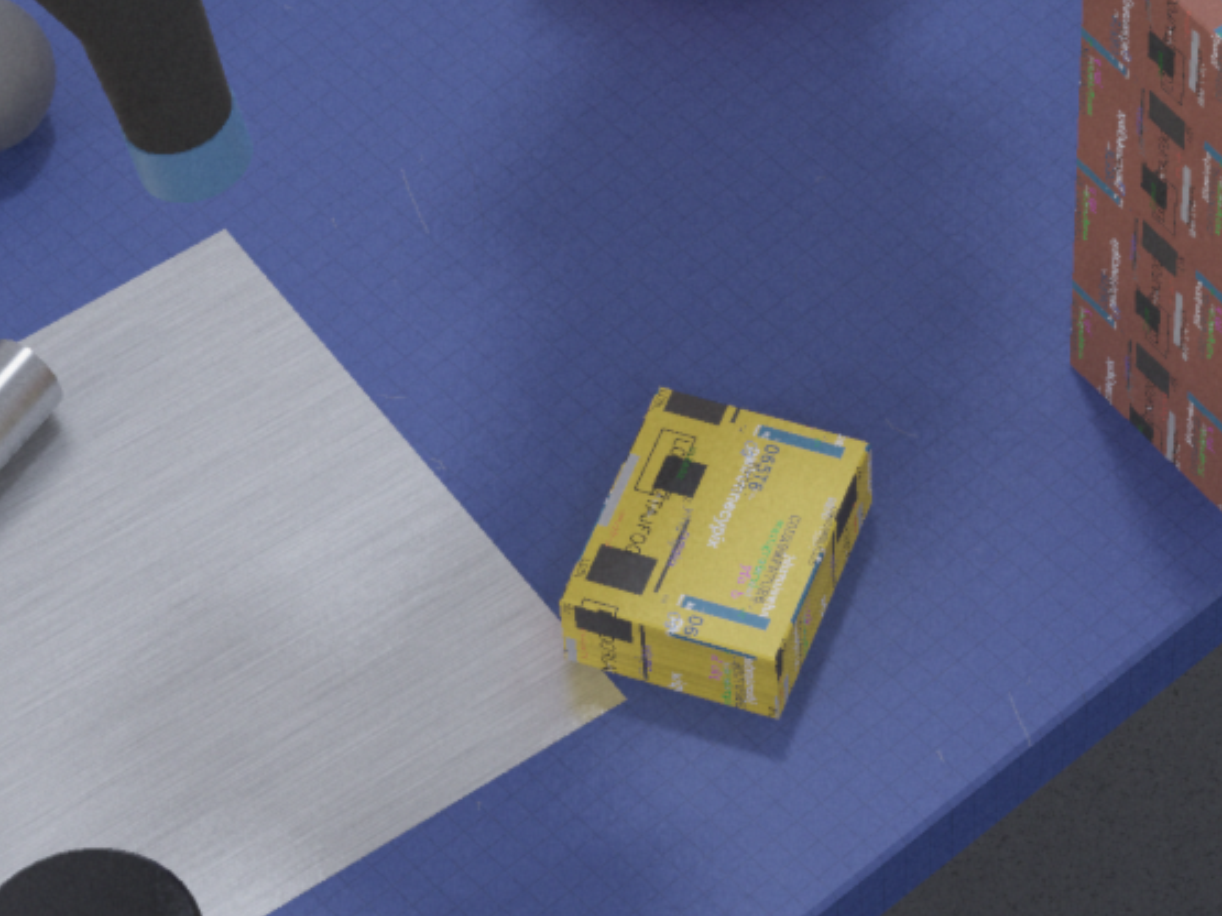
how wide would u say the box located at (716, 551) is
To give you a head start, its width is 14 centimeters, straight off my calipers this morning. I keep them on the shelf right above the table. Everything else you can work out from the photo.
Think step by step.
Actual size = 14.0 cm, as given
So the width is 14.0 cm.
